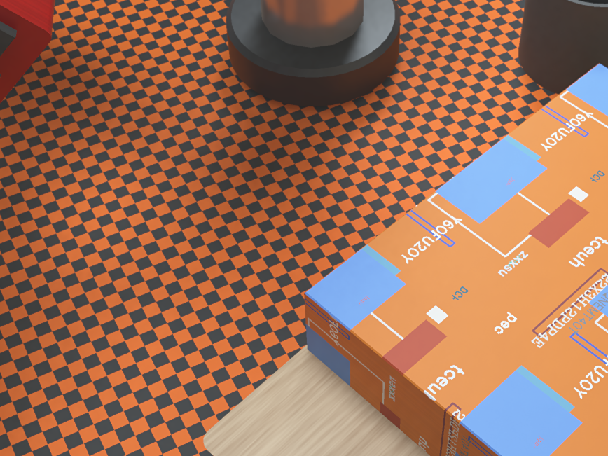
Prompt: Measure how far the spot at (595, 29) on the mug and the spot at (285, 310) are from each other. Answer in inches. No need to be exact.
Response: Approx. 11in.

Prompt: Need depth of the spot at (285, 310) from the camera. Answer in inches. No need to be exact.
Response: Approx. 27in.

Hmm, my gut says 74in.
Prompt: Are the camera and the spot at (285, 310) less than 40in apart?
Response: Yes.

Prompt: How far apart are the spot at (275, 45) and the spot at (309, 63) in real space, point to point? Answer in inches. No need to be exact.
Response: Approx. 1in.

